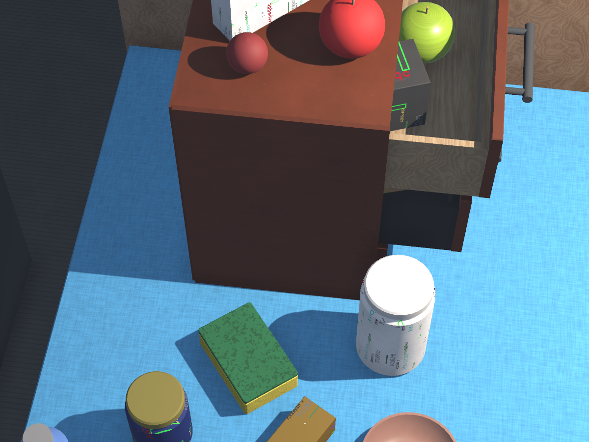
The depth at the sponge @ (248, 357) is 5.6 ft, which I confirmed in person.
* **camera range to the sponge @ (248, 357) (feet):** 5.6
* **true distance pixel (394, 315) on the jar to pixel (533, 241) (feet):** 1.2
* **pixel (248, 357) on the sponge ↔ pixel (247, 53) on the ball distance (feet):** 1.5
